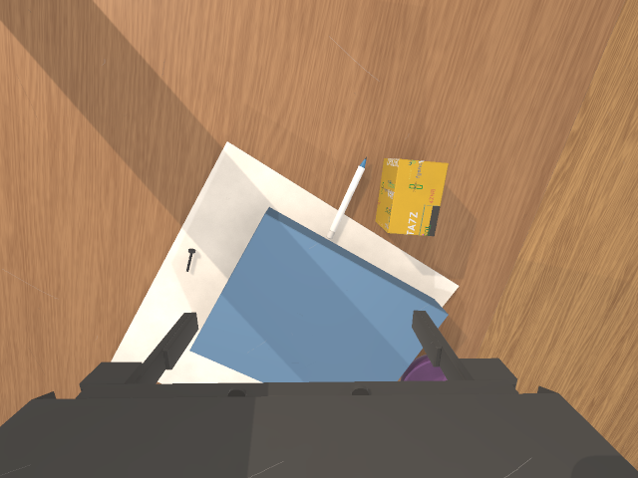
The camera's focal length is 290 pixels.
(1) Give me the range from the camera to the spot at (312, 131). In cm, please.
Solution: roughly 29.8 cm
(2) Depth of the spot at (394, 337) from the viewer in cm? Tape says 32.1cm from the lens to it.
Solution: 32.1 cm
